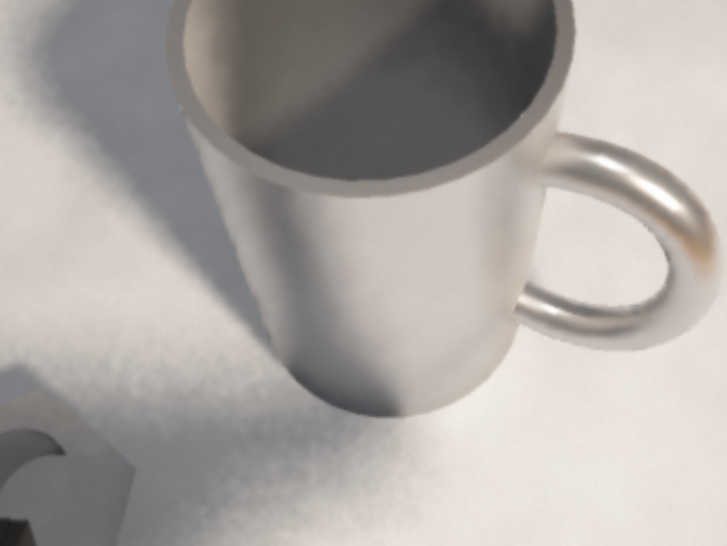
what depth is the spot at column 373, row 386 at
21 cm
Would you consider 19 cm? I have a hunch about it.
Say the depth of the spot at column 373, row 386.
21 cm
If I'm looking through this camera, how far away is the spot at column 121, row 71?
29 cm
